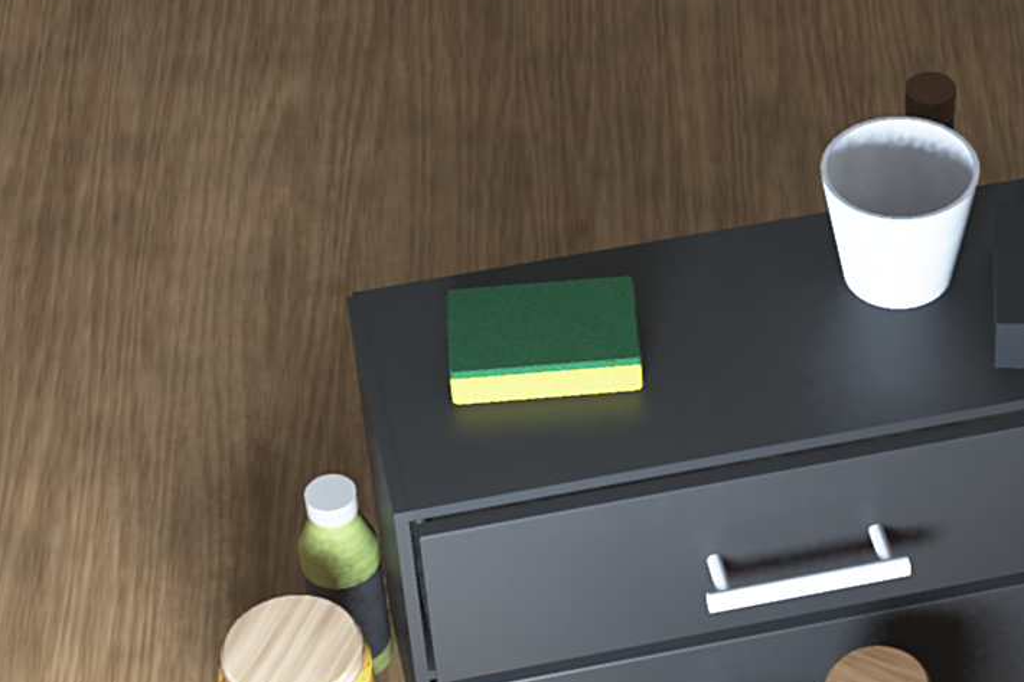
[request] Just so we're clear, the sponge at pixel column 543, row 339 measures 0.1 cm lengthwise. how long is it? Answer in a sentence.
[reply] About 0.1 meters, going by the photo. Is 0.1 cm a typo?
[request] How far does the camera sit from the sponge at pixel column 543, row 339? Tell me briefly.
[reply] 1.8 meters.
